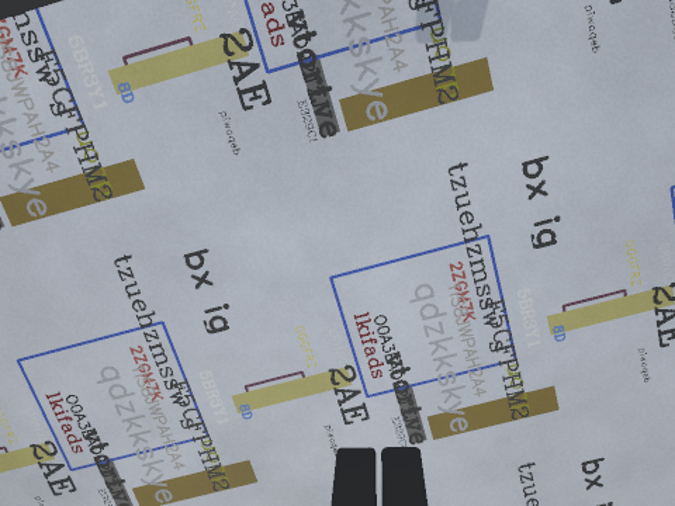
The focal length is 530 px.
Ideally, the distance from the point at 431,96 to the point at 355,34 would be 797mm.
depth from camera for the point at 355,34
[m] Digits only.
0.142
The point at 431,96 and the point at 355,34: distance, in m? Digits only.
0.026
